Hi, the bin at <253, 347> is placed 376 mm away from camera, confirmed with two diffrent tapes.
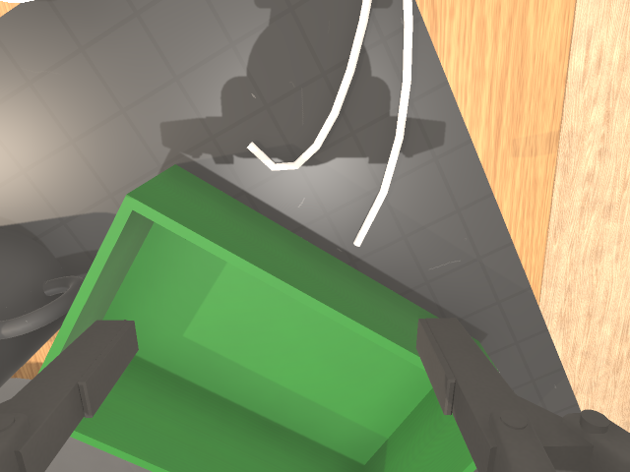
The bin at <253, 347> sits 376 mm from the camera.
